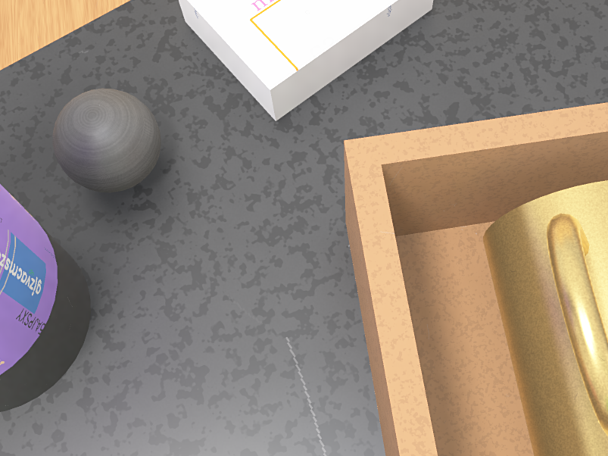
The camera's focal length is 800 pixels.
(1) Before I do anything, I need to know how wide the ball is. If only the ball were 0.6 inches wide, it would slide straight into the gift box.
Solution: It's about 1.6 inches across.
